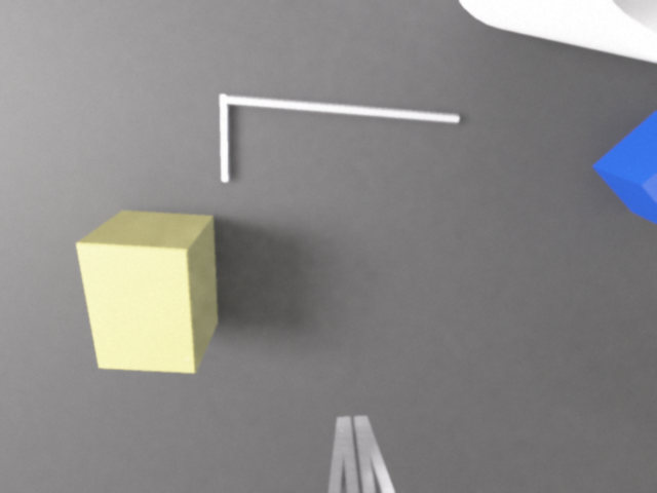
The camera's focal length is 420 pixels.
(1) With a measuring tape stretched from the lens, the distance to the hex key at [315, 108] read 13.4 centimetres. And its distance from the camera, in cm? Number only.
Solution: 13.4
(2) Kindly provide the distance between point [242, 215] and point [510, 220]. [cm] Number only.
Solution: 9.6
